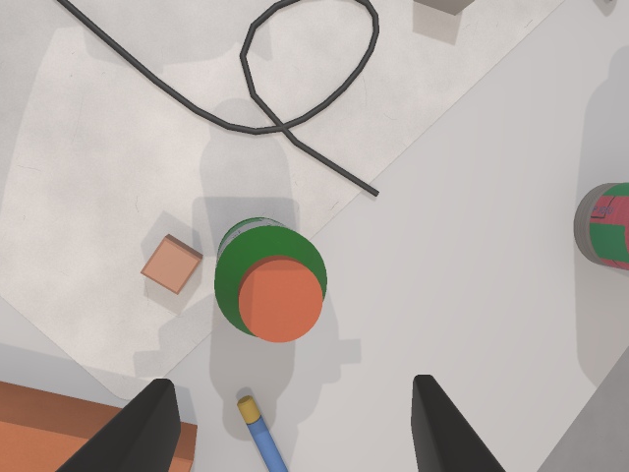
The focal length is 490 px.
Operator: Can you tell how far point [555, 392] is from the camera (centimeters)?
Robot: ~33.4 centimeters
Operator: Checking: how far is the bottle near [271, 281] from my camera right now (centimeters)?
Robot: ~17.3 centimeters
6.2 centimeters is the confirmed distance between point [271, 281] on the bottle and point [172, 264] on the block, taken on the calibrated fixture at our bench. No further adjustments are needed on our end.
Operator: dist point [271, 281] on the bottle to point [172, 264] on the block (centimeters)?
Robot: 6.2 centimeters
